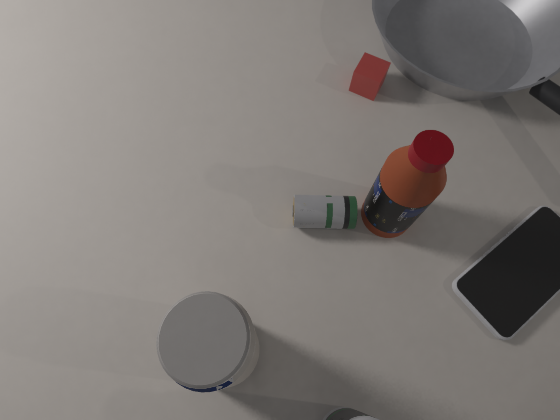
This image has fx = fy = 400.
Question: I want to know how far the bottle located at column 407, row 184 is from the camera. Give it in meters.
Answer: Relative to the camera, the bottle located at column 407, row 184 sits at a depth of 0.316 metres.

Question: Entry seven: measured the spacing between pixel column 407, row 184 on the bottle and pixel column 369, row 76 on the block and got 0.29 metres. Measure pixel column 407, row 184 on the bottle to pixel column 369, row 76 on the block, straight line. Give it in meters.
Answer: The direct distance between pixel column 407, row 184 on the bottle and pixel column 369, row 76 on the block works out to 0.29 metres.

